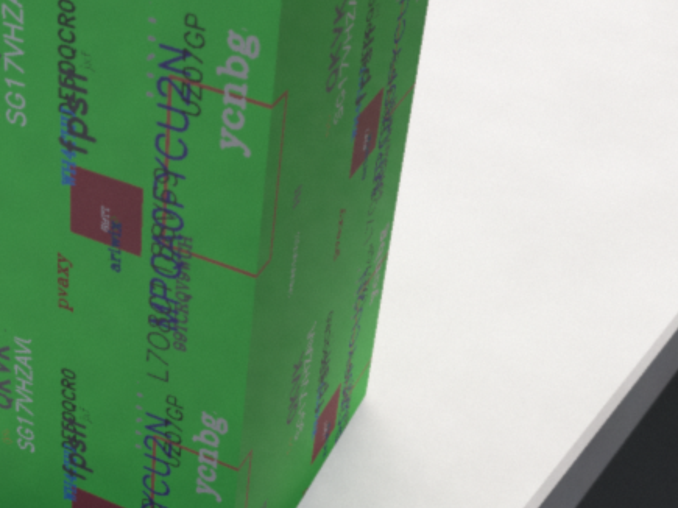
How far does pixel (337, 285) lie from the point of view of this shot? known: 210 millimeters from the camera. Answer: 210 millimeters
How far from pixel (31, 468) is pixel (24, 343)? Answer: 26 millimeters
